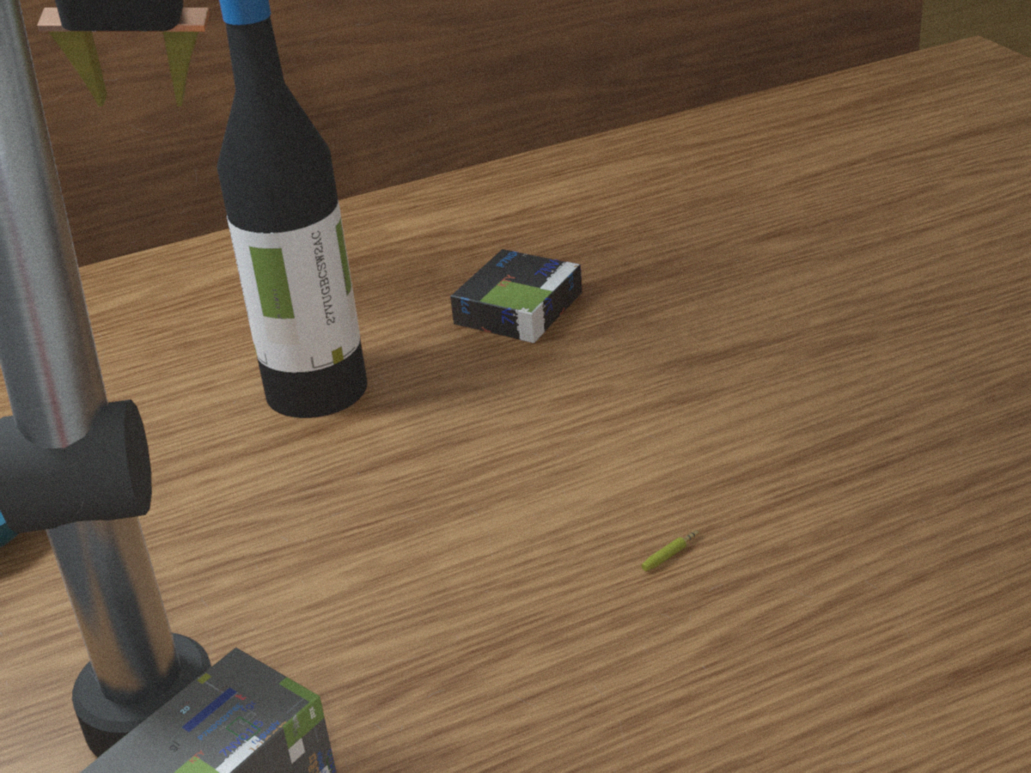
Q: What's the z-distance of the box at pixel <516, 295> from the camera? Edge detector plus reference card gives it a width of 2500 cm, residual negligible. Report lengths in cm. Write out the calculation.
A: 2500 cm can't be right, so I'll go by the picture.
True span ≈ 8.5 cm
Edge pixels: (463, 284), (569, 306)
Span in the image = √((569 − 463)² + (306 − 284)²) = 108 px
Focal length ≈ 1410 px
Distance from the camera = focal length × true span / span in the image = 1410 × 8.5 / 108 = 111.0 cm
